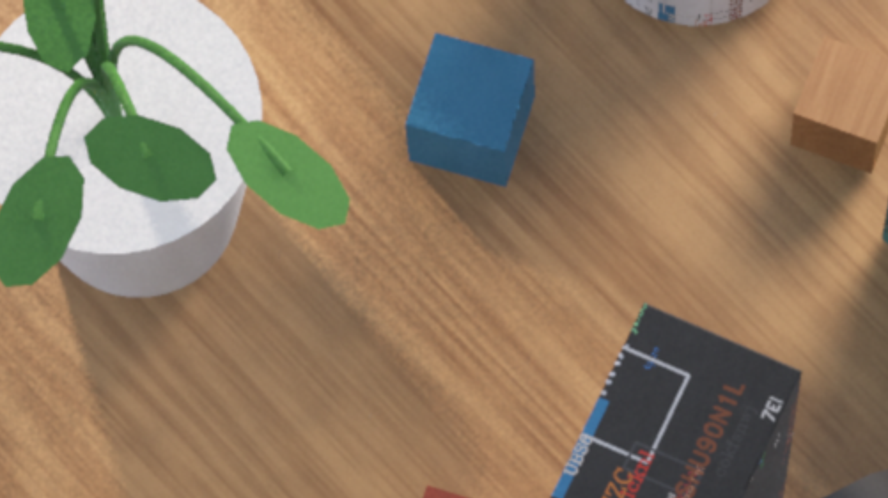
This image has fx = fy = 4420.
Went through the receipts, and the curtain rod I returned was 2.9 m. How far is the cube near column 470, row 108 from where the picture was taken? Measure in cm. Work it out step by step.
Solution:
True size ≈ 4.2 cm
Opposite edges: (415, 94), (524, 125)
Size in the image = √((524 − 415)² + (125 − 94)²) = 113 px
Distance from the camera = focal length × true size ÷ size in the image = 4420 × 4.2 ÷ 113 = 164.3 cm
